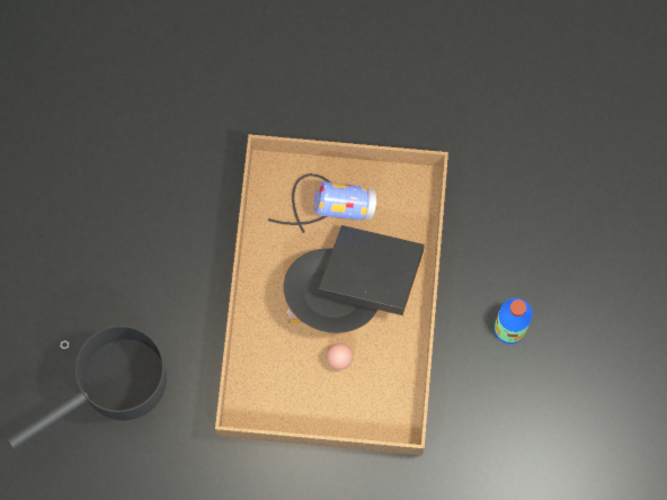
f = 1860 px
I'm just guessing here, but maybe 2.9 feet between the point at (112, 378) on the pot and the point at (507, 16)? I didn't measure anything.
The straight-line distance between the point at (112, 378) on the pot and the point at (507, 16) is 3.6 feet.
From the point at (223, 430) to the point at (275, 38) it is 2.8 feet.
